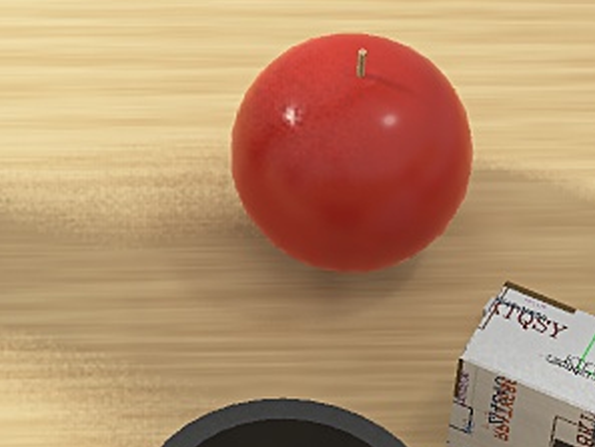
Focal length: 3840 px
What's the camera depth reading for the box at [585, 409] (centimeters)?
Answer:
116.5cm
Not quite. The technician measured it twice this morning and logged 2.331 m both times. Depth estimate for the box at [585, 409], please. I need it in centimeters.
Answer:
233.1cm
